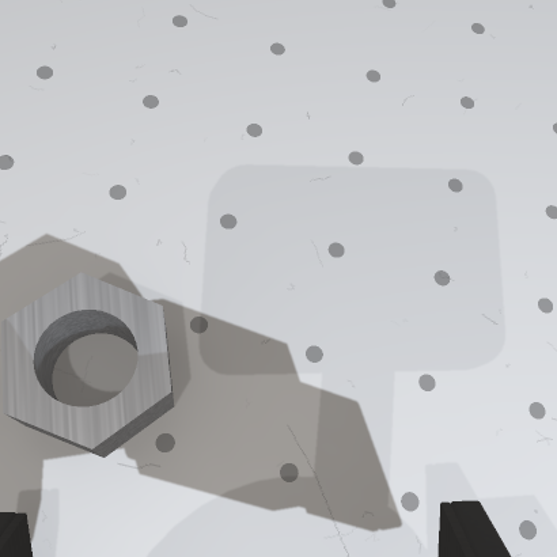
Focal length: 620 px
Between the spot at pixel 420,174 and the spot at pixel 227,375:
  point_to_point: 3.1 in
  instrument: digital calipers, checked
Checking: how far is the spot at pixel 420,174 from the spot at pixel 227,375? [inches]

3.1 in

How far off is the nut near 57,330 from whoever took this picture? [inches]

5.2 in

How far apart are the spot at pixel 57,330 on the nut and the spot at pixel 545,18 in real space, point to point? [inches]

7 in

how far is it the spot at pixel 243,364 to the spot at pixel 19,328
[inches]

2 in

